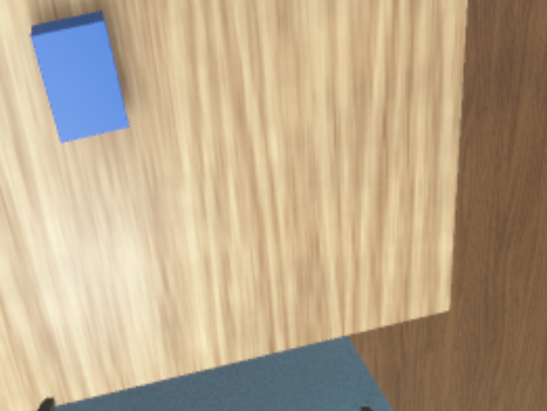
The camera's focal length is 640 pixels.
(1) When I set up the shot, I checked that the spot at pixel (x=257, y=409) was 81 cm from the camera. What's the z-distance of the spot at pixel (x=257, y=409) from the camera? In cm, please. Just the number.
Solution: 81
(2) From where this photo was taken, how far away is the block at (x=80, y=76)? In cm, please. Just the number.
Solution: 35.6
